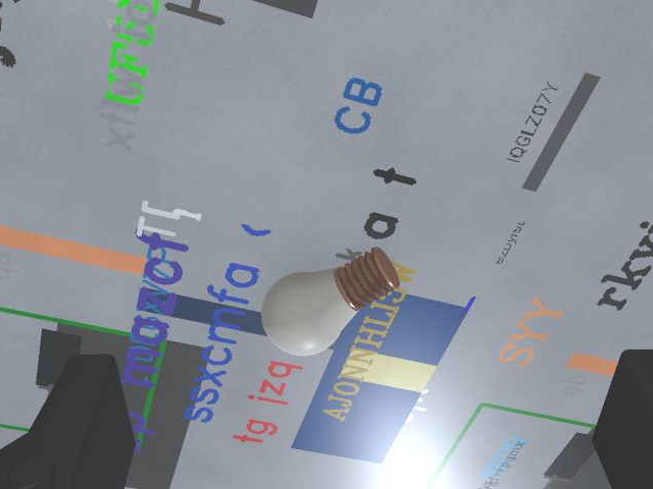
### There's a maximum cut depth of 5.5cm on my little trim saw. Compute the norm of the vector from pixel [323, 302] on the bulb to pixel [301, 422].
7.6cm

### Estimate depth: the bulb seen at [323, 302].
19.1cm

